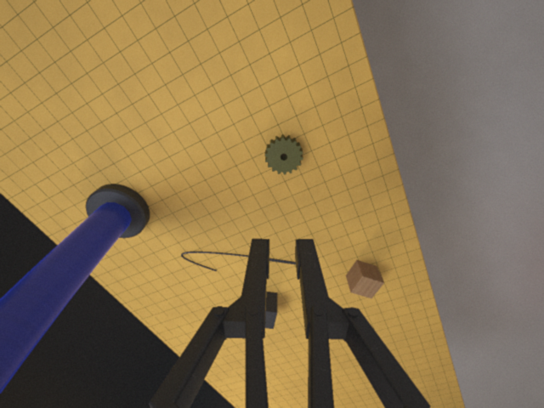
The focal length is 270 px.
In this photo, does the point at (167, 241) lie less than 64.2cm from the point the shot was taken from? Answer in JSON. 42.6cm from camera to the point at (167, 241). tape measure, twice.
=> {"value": true}
